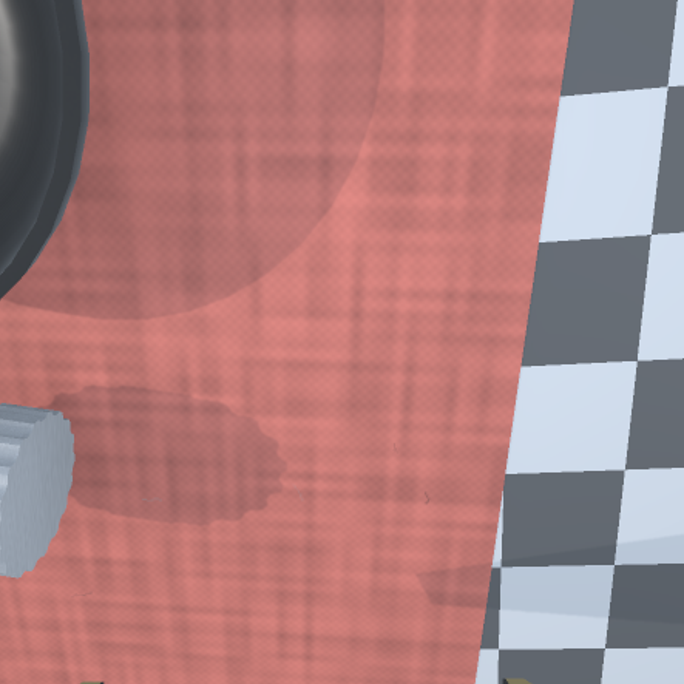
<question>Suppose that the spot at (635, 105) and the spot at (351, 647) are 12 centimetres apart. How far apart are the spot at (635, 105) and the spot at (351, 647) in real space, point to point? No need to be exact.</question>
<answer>12 centimetres.</answer>
